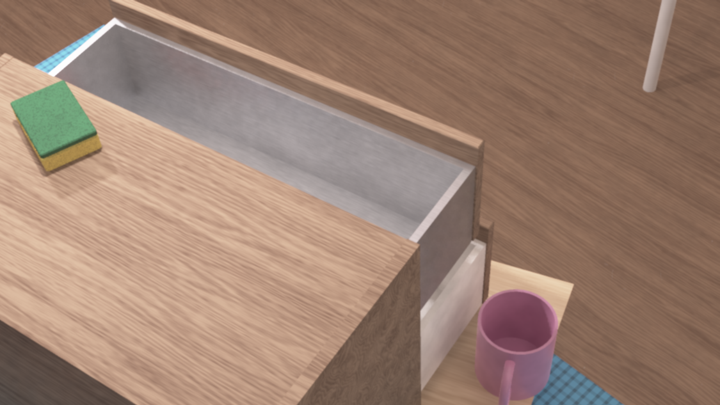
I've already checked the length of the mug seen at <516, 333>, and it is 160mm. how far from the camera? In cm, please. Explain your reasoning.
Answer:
Actual span = 16.0 cm (your figure)
Edges: (512, 400), (520, 289)
Apparent span = √((520 - 512)² + (400 - 289)²) = 111 px
Focal length ≈ 1010 px
Distance = focal length · actual span / apparent span = 1010 · 16.0 / 111 = 145.6 cm
